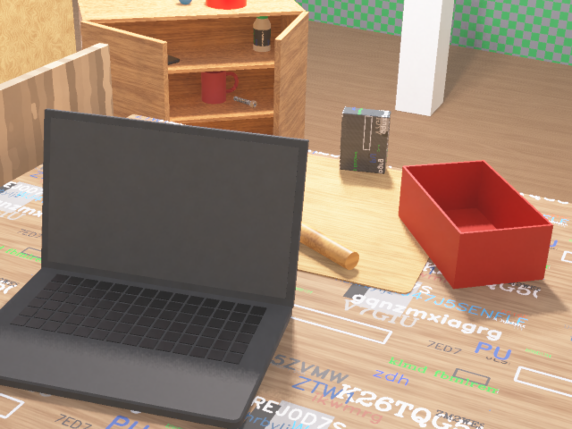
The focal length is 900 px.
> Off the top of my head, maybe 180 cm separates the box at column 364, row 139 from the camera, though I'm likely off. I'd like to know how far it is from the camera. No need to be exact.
approx. 138 cm
